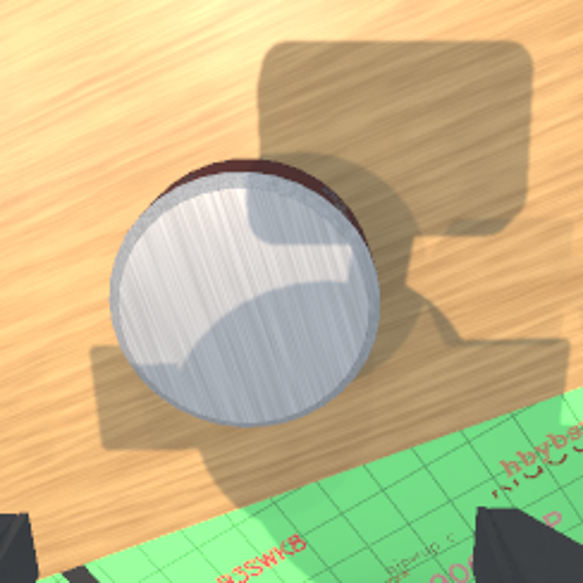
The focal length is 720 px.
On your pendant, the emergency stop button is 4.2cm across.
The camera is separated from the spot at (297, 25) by 22.8cm.
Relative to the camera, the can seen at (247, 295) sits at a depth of 22.1cm.
